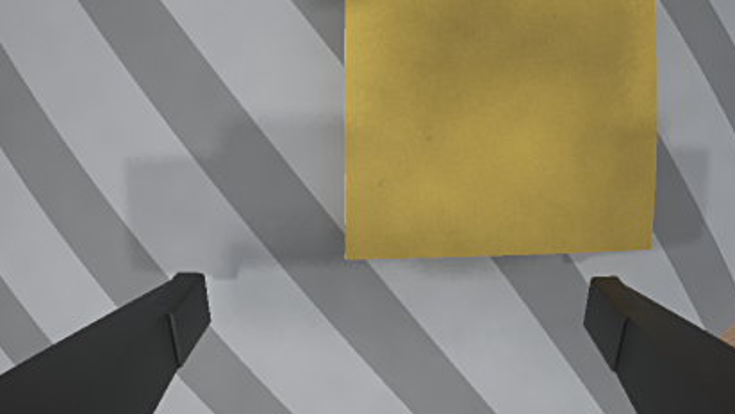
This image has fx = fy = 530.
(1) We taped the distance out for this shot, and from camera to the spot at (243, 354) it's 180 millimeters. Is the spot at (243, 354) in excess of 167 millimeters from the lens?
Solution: Yes
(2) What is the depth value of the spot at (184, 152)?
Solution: 170 millimeters
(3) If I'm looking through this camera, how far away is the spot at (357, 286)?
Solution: 179 millimeters
